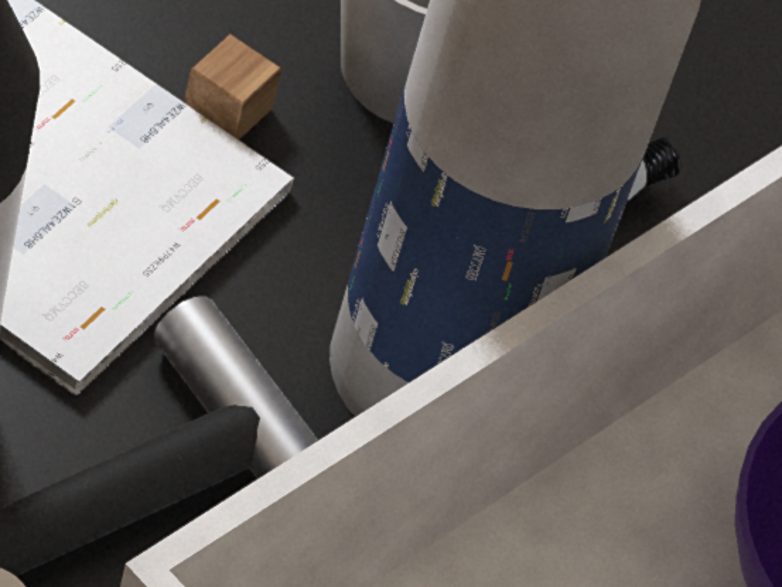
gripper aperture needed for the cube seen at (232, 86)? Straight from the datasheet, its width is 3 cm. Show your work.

Physical size = 3.0 cm (given)
There's nothing to calculate: the width is 3.0 cm.
